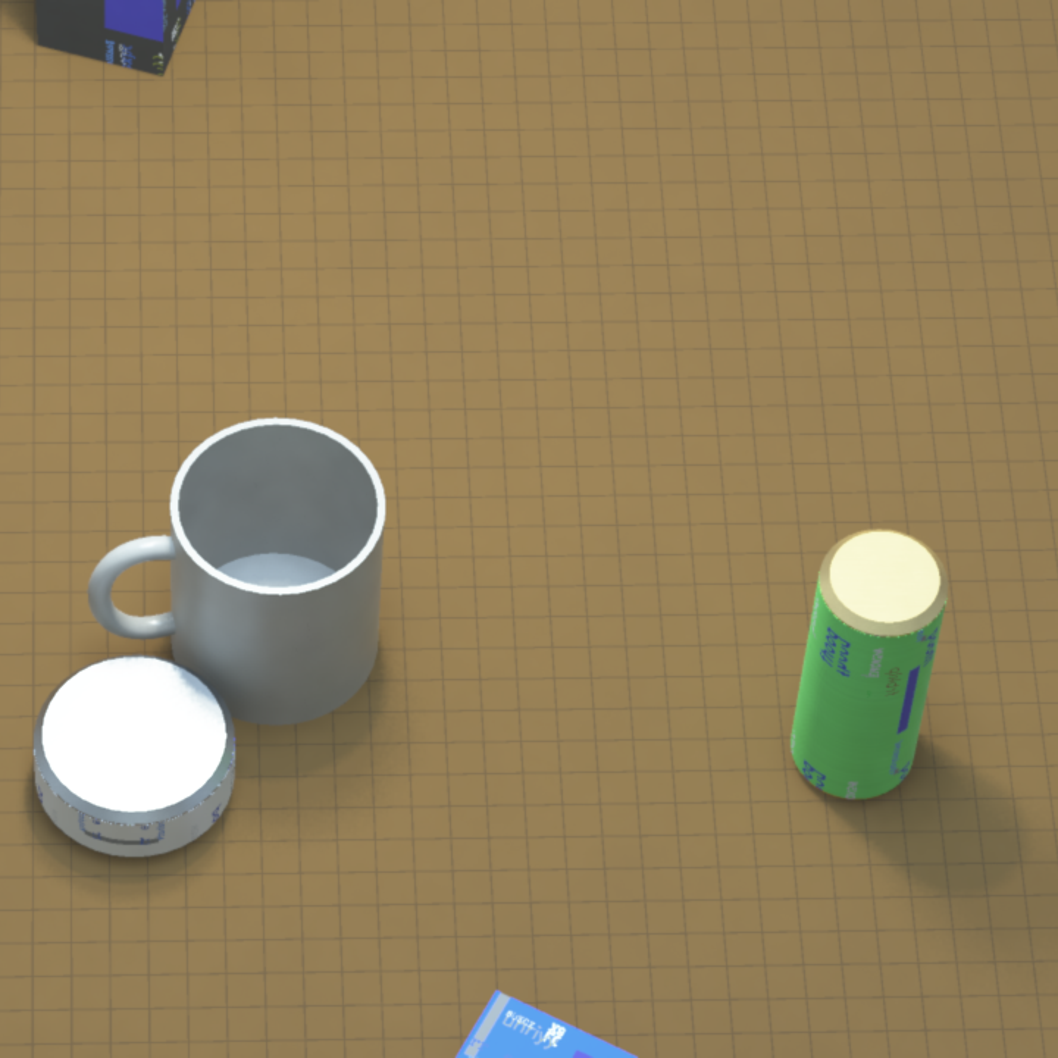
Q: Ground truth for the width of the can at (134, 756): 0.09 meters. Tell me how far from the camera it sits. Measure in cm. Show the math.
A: Actual size = 9.0 cm (your figure)
Endpoints: (34, 756), (234, 756)
Size in the image = 234 − 34 = 200 px
Focal length ≈ 5300 px
Distance = focal length × actual size / size in the image = 5300 × 9.0 / 200 = 238.5 cm
